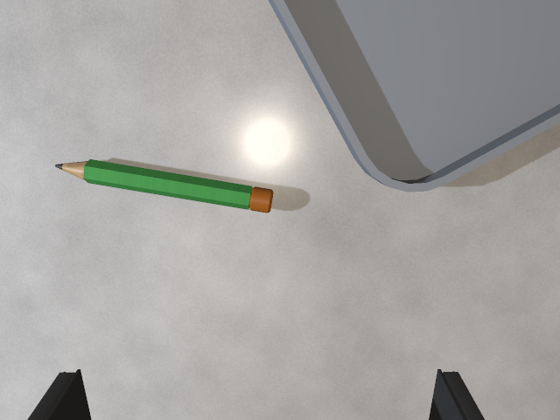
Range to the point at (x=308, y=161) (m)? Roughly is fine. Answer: 0.18
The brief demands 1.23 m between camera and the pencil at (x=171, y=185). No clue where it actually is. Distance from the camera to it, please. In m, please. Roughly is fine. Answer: 0.17
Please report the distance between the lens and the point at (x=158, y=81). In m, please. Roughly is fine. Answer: 0.17
